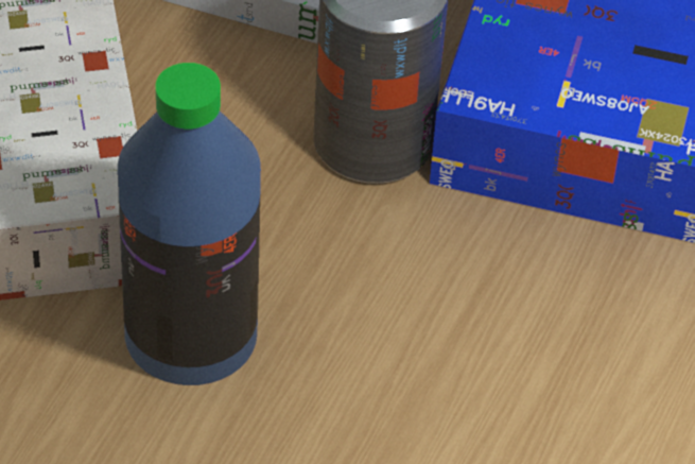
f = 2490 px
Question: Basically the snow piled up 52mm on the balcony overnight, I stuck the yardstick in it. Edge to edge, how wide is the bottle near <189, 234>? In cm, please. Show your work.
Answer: Distance from the camera ≈ 119.4 cm
Edge pixels: (120, 224), (259, 224)
Size in the image = 259 - 120 = 139 px
Real size = distance from the camera · size in the image / focal length = 119.4 · 139 / 2490 = 6.7 cm
